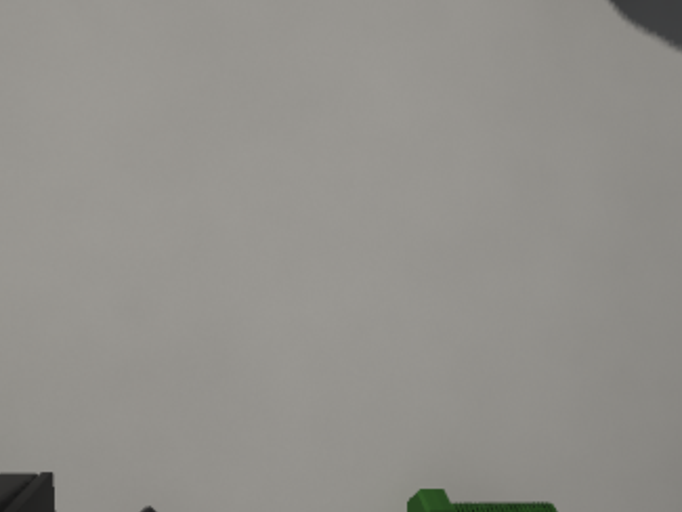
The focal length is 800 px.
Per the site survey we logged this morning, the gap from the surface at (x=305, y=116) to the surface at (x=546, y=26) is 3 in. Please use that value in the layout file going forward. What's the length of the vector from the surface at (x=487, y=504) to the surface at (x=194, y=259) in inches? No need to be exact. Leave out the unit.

4

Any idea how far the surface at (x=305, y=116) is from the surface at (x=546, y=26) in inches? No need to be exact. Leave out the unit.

3

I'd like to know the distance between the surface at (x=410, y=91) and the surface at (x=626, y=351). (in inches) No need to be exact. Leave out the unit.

4

